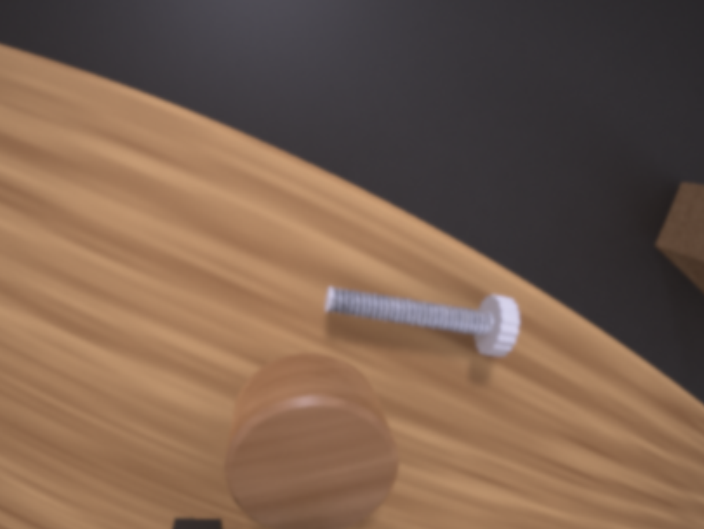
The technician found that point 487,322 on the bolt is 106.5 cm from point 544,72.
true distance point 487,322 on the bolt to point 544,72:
106.5 cm
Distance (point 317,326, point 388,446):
4 cm
